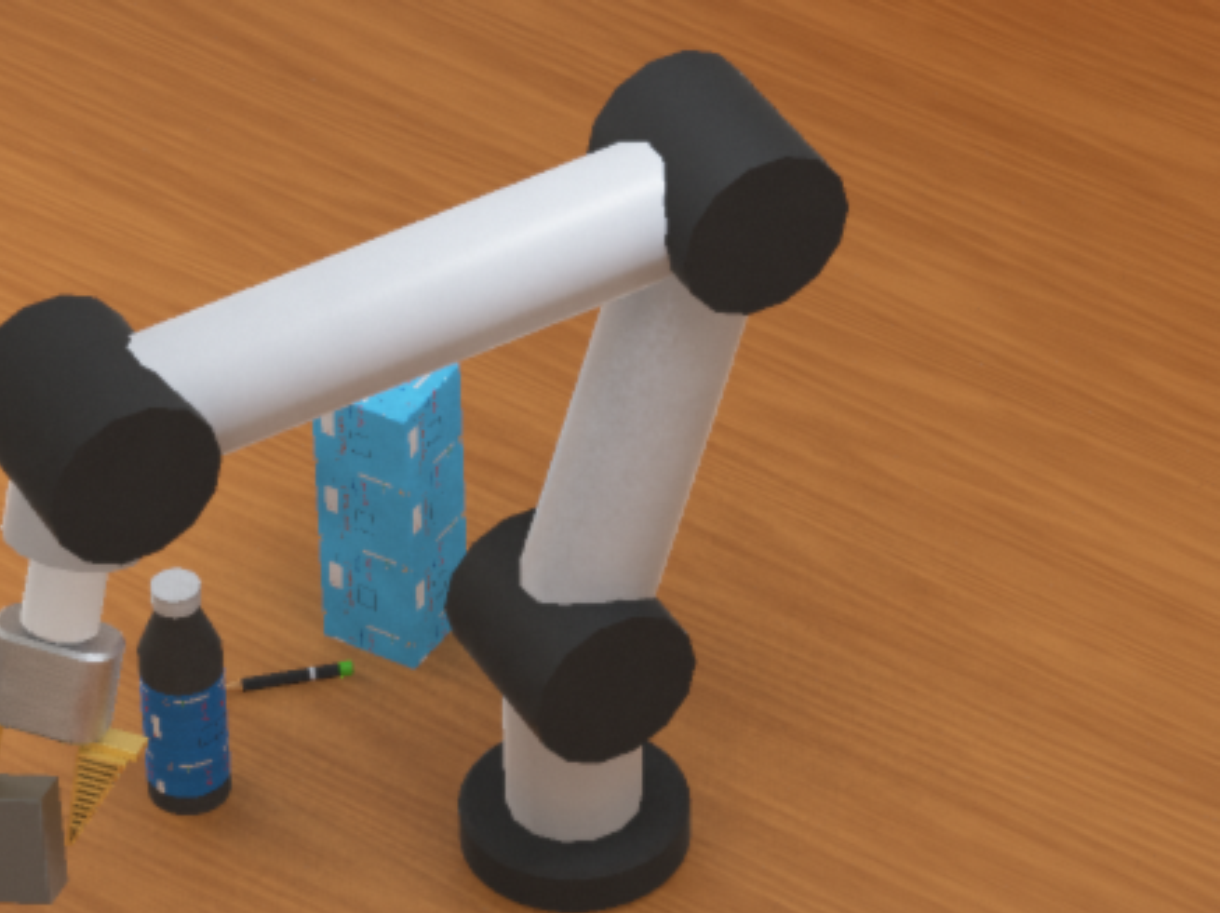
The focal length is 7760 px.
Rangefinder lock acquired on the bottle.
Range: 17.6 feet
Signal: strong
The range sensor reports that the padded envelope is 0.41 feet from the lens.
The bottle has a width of 0.2 feet.
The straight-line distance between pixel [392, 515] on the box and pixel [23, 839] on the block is 1.5 feet.
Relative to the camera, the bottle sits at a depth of 17.6 feet.
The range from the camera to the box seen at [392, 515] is 17.9 feet.
